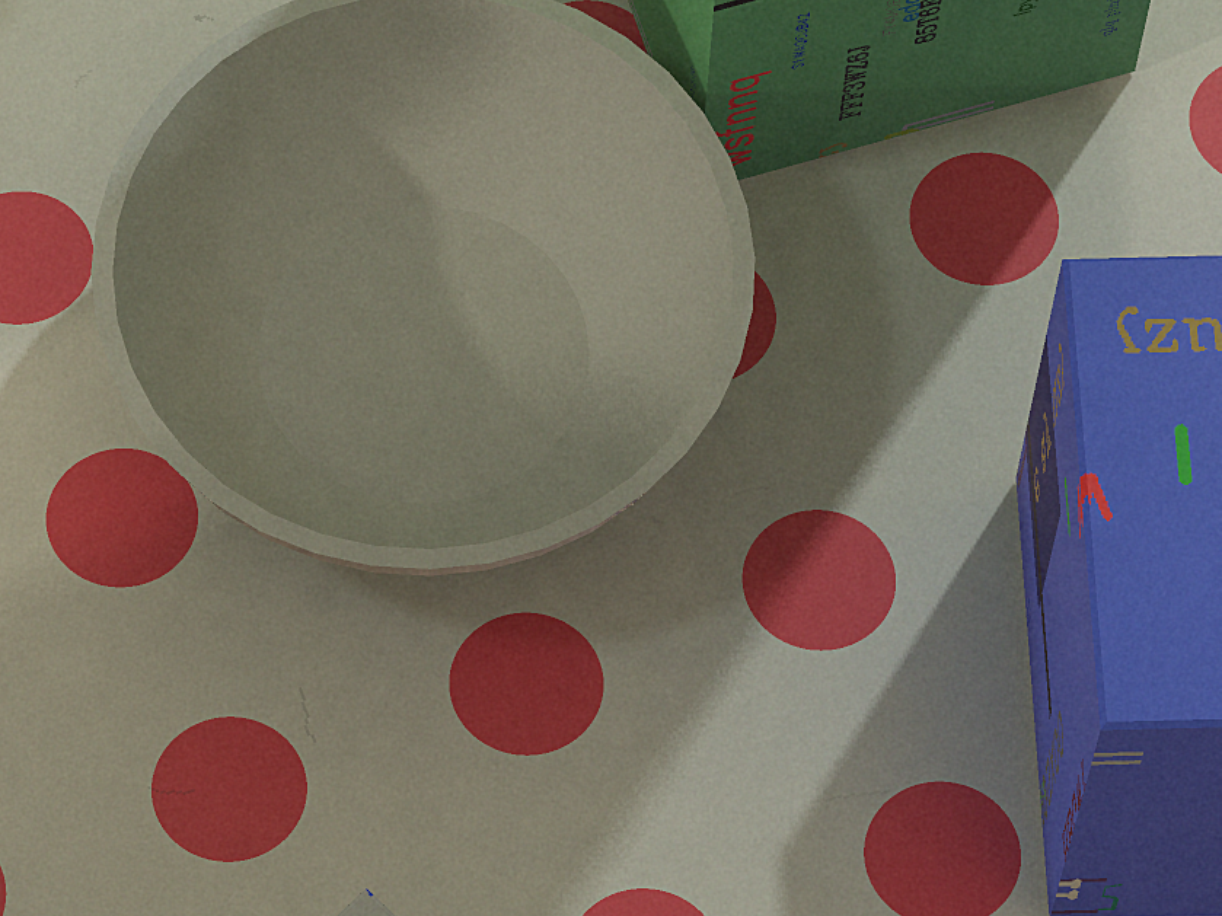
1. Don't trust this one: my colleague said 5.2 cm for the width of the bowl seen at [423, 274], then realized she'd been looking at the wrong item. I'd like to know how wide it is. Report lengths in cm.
The span of the bowl seen at [423, 274] from edge to edge is 9.2 cm.
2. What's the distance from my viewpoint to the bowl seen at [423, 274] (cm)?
Measured from the camera, the bowl seen at [423, 274] is 84.7 cm away.
